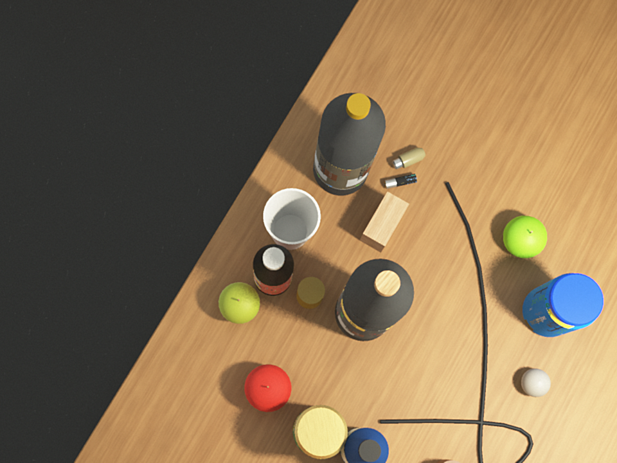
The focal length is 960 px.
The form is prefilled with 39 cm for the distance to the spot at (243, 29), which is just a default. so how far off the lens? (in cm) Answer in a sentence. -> The camera is separated from the spot at (243, 29) by 236 cm.
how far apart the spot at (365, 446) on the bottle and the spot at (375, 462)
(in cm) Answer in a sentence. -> Measured point to point, the spot at (365, 446) on the bottle and the spot at (375, 462) are 4 cm apart.
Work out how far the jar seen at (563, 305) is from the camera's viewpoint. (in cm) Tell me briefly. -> The depth of the jar seen at (563, 305) is 136 cm.
